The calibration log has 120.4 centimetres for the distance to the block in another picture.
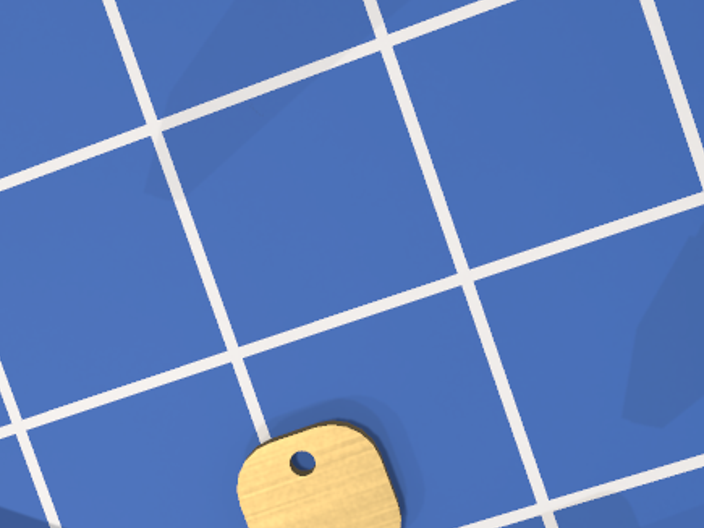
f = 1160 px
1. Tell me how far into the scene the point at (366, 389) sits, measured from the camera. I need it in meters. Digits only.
0.179
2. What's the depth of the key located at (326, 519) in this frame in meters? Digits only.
0.178
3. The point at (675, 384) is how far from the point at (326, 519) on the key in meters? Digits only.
0.056
